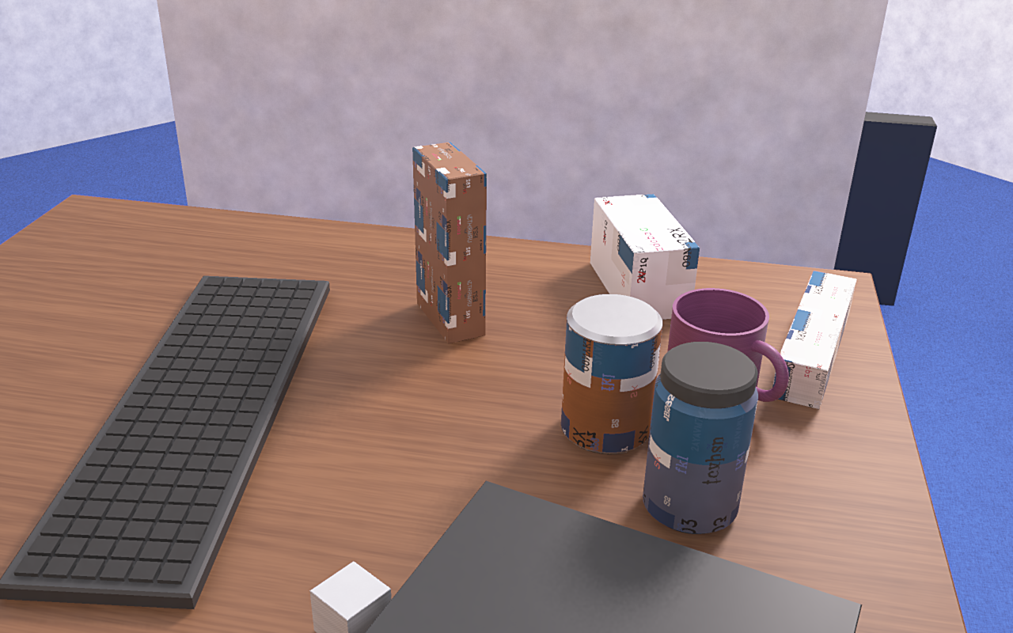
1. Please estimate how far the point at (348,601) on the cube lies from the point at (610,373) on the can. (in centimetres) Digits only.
26.3
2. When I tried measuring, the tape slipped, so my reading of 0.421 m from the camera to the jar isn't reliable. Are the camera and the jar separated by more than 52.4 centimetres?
Yes.
